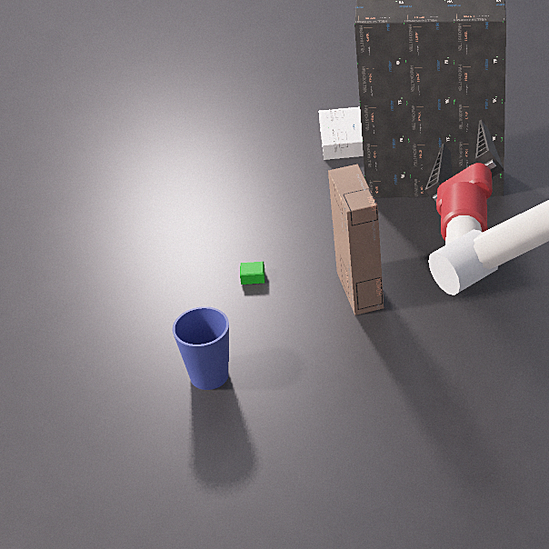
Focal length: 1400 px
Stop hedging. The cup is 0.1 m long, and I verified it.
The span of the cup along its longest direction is 0.1 m.
